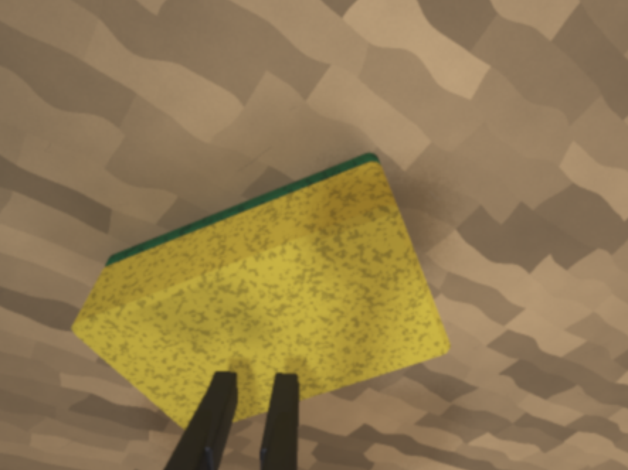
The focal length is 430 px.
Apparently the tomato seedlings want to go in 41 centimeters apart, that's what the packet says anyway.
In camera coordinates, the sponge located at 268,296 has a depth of 13 centimeters.
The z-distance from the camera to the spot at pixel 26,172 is 15 centimeters.
